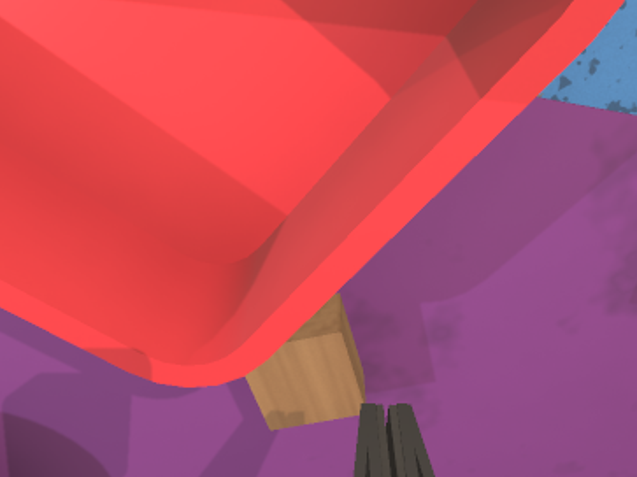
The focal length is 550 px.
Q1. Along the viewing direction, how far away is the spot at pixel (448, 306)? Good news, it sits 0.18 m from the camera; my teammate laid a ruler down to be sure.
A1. 0.18 m

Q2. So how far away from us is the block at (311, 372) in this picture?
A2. About 0.17 m

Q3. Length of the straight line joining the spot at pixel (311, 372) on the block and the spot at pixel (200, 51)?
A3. About 0.097 m

